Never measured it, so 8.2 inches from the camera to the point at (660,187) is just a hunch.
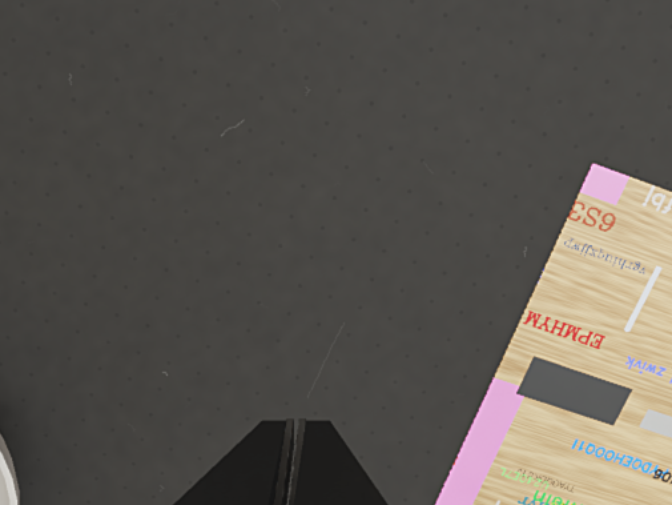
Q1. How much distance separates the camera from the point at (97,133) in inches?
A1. 12.1 inches

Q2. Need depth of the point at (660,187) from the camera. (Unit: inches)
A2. 12.2 inches

